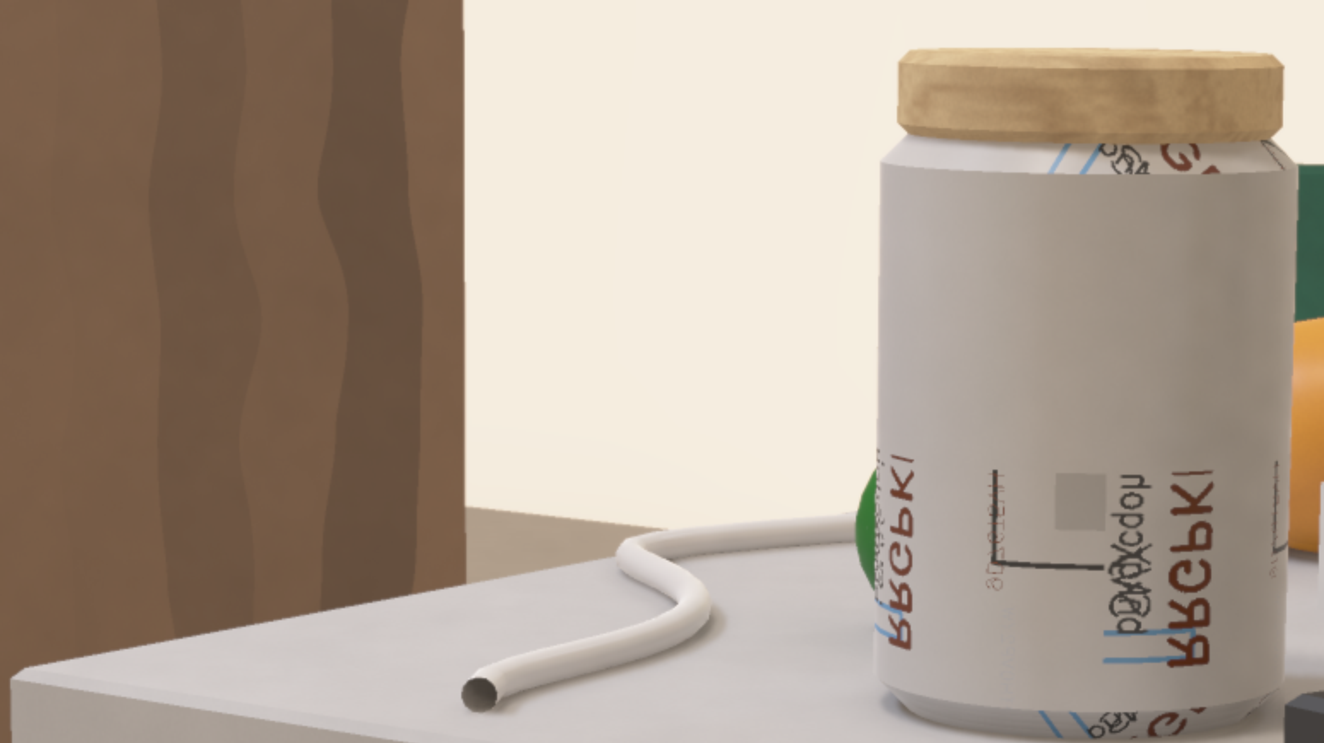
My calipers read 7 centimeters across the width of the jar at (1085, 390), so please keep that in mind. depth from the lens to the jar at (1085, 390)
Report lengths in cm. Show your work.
Actual span = 7.0 cm (from the question)
Edge pixels: (877, 388), (1290, 397)
Span in the image = sqrt((1290 - 877)^2 + (397 - 388)^2) = 413 px
Focal length: about 3980 px
Depth = focal length * actual span / span in the image = 3980 * 7.0 / 413 = 67.5 cm
